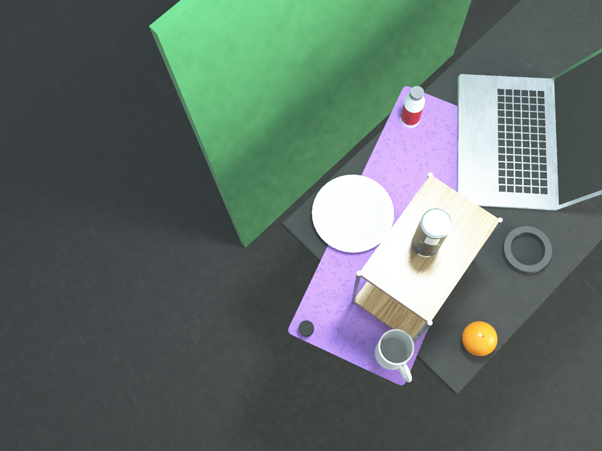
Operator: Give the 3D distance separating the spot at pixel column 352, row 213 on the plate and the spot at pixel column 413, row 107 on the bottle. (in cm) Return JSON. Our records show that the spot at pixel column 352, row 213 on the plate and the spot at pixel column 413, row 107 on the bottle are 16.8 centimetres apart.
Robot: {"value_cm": 16.8}
